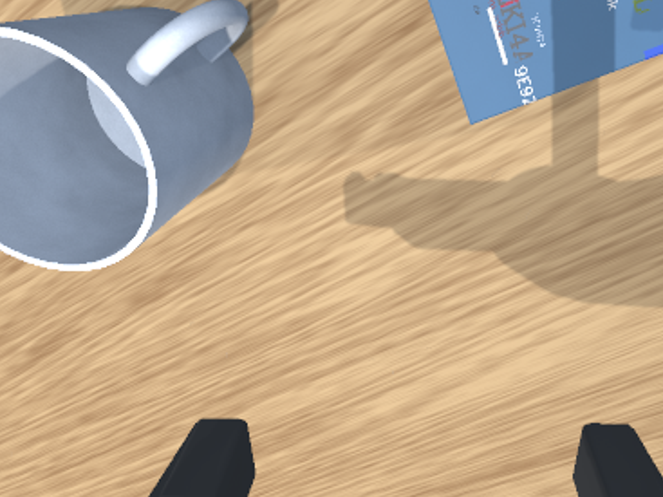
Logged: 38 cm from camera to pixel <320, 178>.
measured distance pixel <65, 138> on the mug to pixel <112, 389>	24 cm
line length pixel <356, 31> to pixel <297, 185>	11 cm
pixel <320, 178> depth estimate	38 cm
